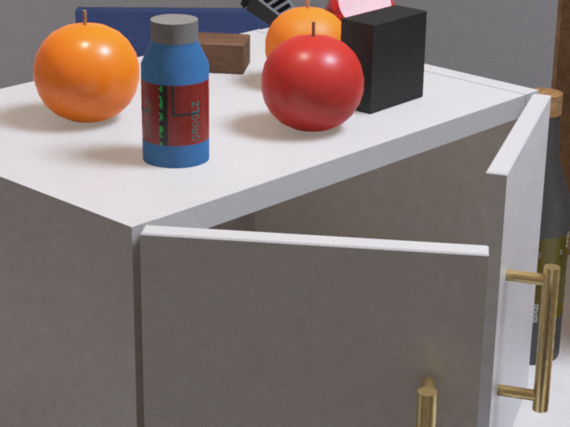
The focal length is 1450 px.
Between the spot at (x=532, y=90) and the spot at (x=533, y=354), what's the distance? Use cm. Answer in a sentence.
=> I get 24.3 centimetres.
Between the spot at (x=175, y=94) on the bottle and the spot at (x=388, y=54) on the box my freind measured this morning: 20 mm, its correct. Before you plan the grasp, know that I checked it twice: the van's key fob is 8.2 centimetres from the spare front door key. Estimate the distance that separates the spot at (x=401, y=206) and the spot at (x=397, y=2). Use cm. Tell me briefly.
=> About 413 centimetres, straight-line.
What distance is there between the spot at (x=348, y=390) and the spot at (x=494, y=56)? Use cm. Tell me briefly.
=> approx 429.1 centimetres
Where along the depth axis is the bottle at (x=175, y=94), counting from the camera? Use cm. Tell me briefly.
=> About 90.6 centimetres.
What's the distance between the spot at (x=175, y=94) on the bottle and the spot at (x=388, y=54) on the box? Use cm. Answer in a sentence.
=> 20 mm can't be right. It looks like about 20 centimetres.
